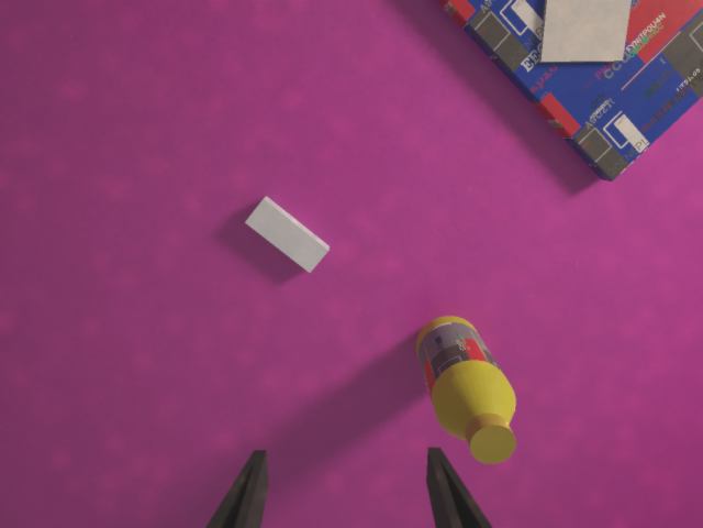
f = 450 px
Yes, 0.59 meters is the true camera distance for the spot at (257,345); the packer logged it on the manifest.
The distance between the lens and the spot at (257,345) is 0.59 meters.
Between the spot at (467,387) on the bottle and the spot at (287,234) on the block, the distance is 0.257 meters.
